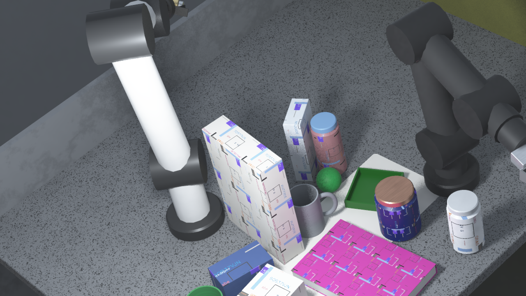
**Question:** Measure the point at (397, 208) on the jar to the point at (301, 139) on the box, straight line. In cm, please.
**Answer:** 29 centimeters

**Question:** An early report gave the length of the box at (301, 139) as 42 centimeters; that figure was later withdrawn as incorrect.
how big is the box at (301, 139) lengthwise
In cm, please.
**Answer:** 19 centimeters

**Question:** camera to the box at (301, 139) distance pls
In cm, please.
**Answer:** 285 centimeters

